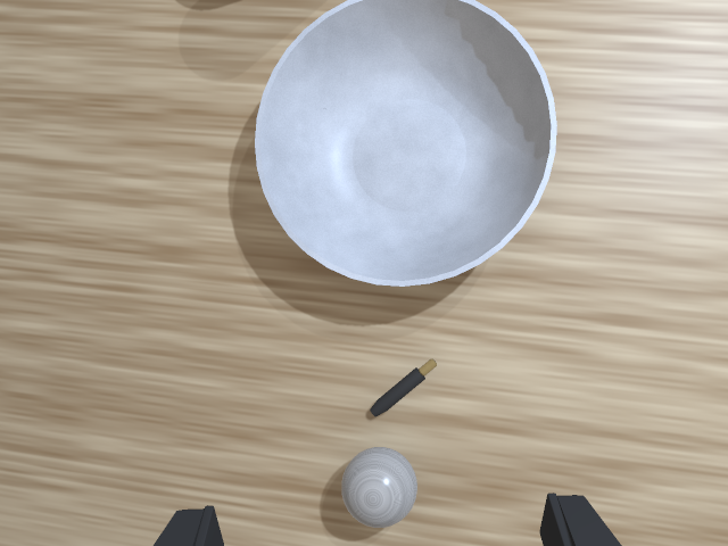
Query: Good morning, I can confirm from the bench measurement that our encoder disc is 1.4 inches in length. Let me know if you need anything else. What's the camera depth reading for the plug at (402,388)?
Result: 13.2 inches, roughly.
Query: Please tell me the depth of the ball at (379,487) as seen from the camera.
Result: Close to 11.9 inches.
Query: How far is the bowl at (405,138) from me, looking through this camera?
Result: The camera is 13.7 inches from the bowl at (405,138).
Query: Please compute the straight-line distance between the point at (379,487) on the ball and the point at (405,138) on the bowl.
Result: 7.9 inches or so.
